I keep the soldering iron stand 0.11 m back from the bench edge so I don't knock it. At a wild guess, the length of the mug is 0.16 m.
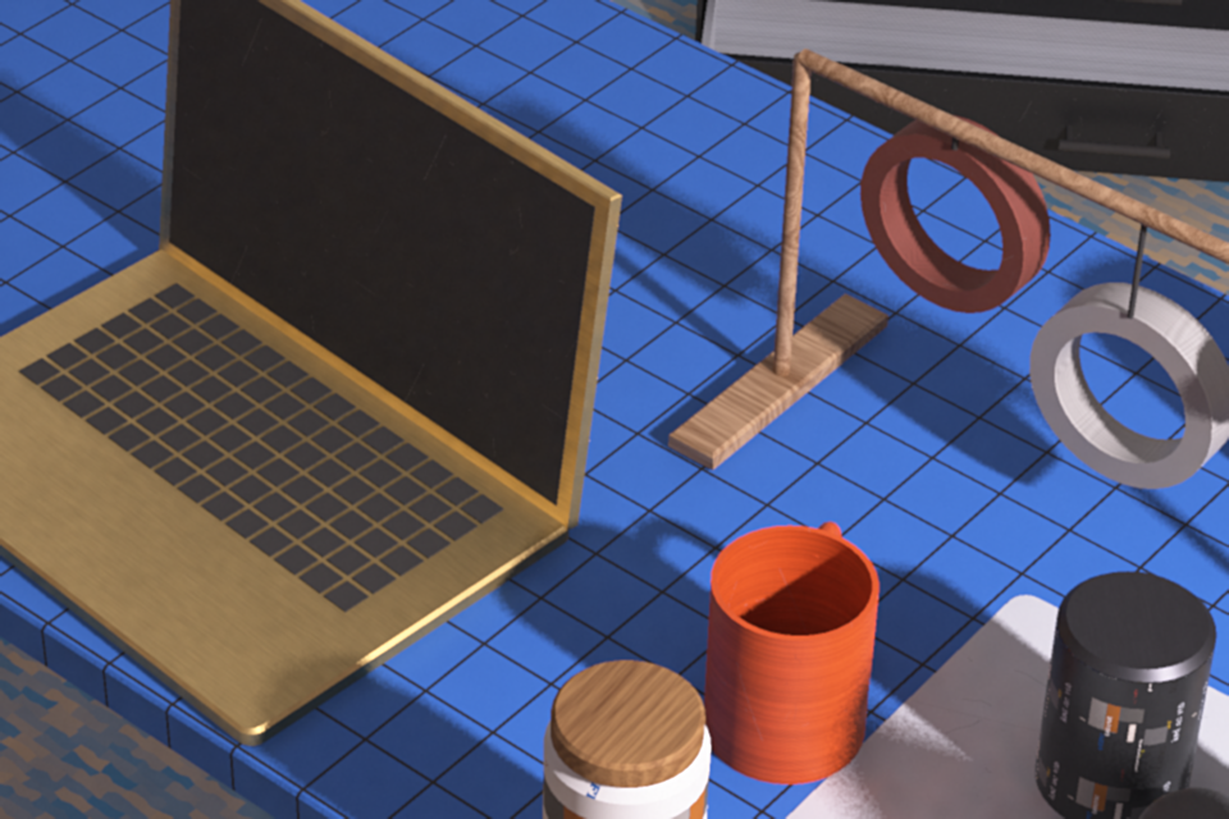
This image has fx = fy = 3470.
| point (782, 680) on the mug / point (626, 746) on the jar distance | 0.14 m |
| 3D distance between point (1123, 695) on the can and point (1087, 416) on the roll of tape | 0.23 m |
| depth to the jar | 1.51 m |
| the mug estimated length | 0.12 m |
